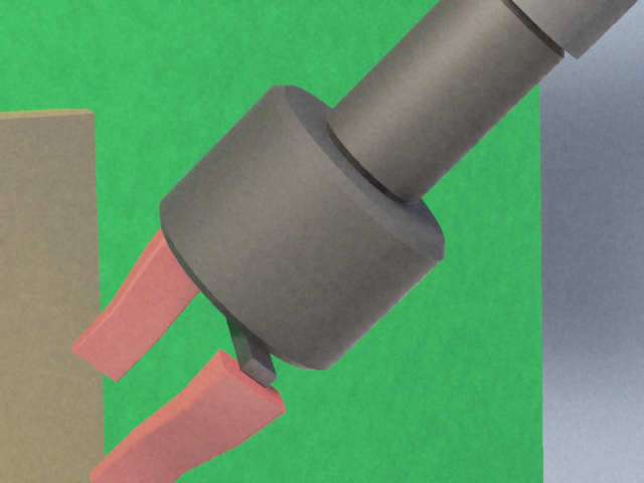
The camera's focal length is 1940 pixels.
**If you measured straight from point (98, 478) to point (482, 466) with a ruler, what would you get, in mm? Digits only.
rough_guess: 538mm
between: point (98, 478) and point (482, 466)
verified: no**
4567

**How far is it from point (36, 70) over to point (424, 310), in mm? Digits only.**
1734

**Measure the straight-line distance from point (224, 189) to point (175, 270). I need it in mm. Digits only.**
90

